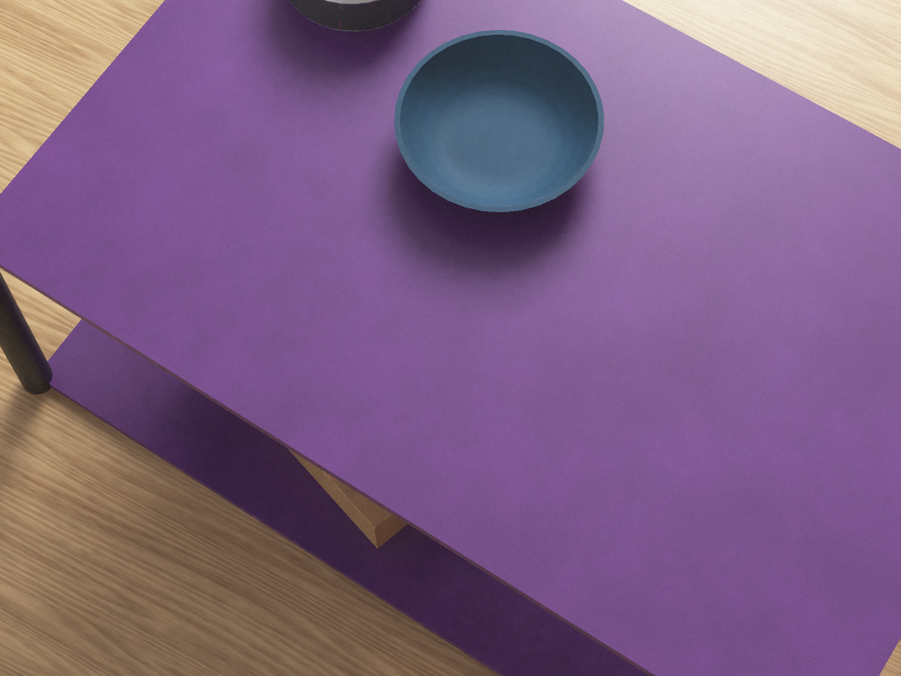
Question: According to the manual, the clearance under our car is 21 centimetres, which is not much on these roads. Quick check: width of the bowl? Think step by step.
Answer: Depth ~ 98.7 cm
Edges: (394, 121), (603, 121)
Span in pixels = 603 - 394 = 209 px
Focal length ~ 1890 px
Physical span = depth * span in pixels / focal length = 98.7 * 209 / 1890 = 10.9 cm
